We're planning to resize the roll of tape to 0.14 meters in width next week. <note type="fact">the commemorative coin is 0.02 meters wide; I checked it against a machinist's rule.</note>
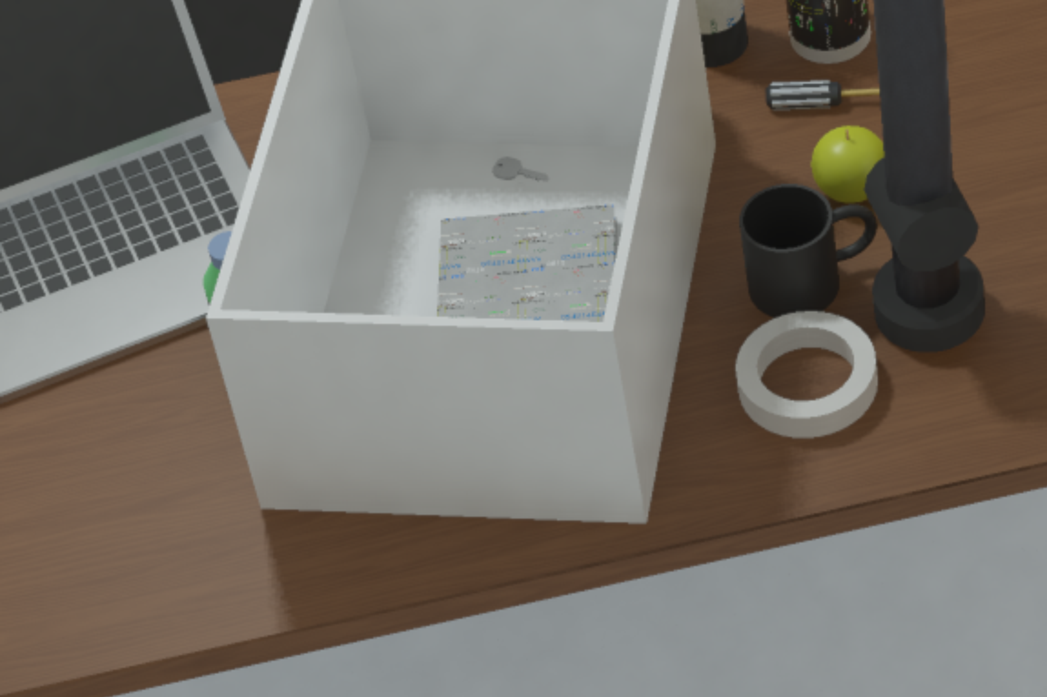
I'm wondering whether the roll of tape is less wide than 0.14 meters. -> Yes.
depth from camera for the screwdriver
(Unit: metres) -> 3.17 meters.
